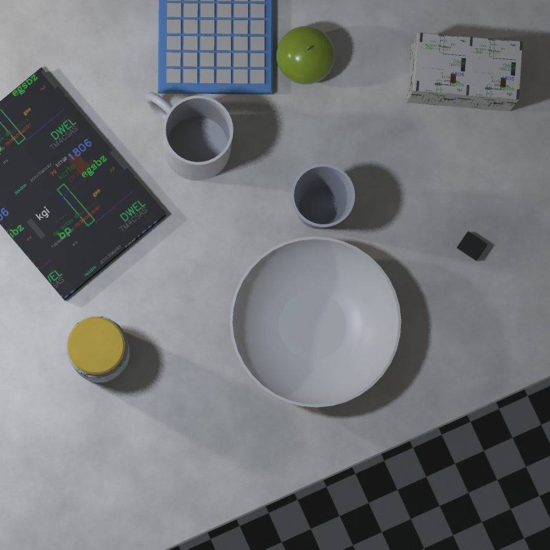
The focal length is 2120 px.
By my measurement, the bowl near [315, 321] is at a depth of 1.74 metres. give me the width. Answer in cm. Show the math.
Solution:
Distance ≈ 174.0 cm (from the question)
Edges: (233, 301), (398, 342)
Size in the image = √((398 − 233)² + (342 − 301)²) = 170 px
Real size = distance × size in the image / focal length = 174.0 × 170 / 2120 = 14.0 cm
